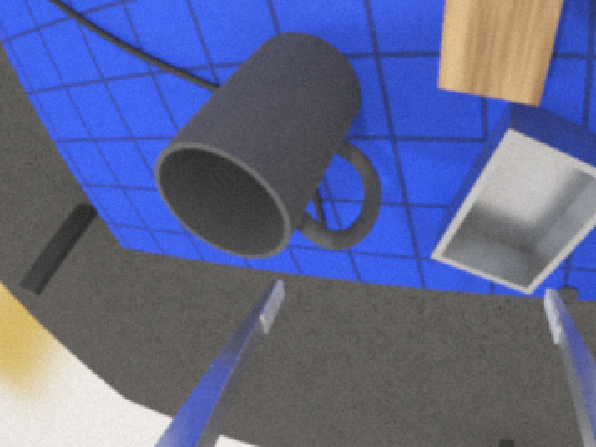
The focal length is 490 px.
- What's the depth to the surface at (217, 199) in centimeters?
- 26.1 cm.
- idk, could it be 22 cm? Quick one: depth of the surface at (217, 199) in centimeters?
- Depth: 26.1 cm.
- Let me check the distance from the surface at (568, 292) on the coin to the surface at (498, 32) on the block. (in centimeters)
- Roughly 22.5 cm.
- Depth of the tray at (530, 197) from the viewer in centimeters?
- Somewhere near 26.8 cm.
